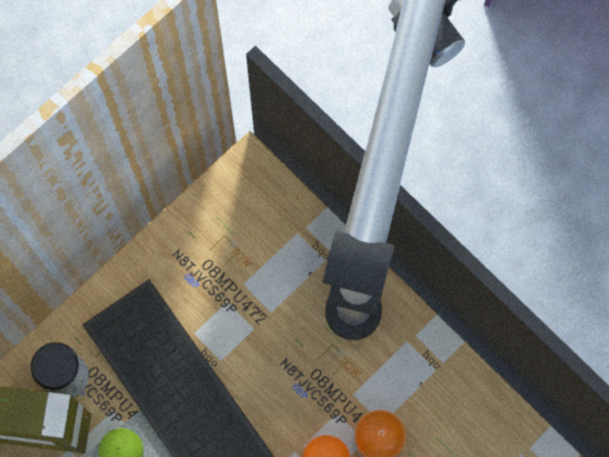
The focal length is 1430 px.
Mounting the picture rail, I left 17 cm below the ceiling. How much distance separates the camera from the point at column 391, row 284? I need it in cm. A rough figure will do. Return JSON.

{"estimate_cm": 232}

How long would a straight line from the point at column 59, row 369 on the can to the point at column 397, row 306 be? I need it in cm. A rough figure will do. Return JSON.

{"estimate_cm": 55}

